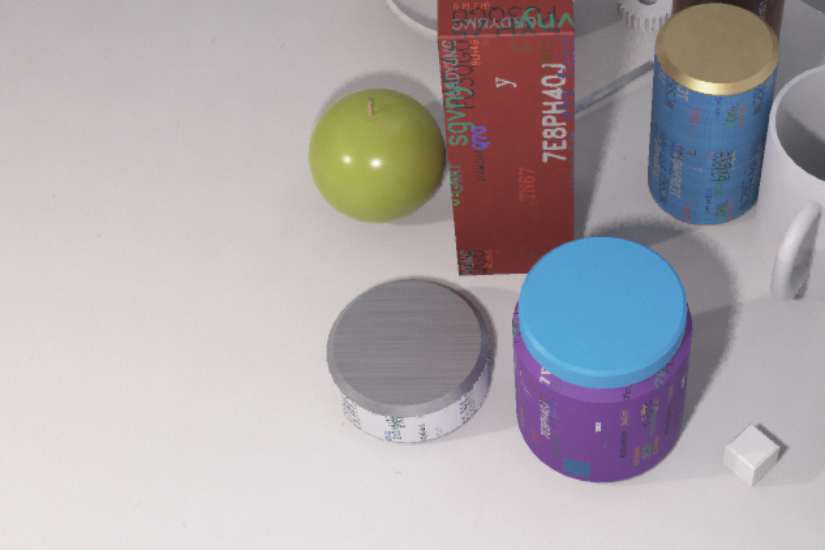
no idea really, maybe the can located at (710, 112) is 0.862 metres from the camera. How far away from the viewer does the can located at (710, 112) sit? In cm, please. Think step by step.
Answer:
Physical size ≈ 6.2 cm
Edge pixels: (652, 110), (768, 117)
Size in pixels = √((768 - 652)² + (117 - 110)²) = 116 px
Focal length ≈ 1680 px
Distance from the camera = focal length × physical size / size in pixels = 1680 × 6.2 / 116 = 89.8 cm
